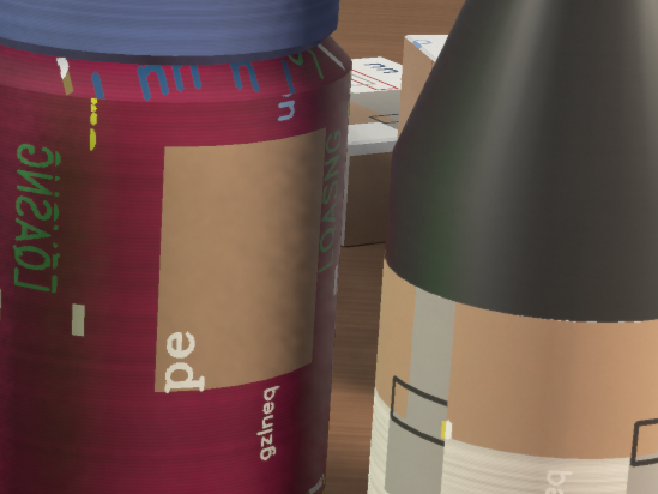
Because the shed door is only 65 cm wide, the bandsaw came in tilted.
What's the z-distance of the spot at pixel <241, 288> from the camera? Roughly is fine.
40 cm

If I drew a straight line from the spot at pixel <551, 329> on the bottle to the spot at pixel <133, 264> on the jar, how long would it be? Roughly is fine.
10 cm

